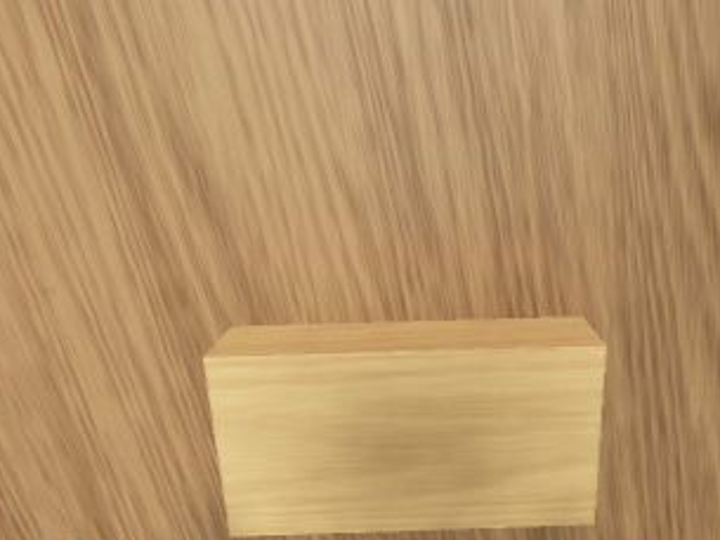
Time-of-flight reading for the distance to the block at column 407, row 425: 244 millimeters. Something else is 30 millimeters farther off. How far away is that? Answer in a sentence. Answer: Going by the figure you gave, it's 274 millimeters.
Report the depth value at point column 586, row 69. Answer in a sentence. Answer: That's 249 millimeters.
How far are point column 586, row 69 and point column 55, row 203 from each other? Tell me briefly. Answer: Straight line: 222 millimeters.
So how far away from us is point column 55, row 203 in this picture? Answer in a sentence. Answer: The depth is 281 millimeters.
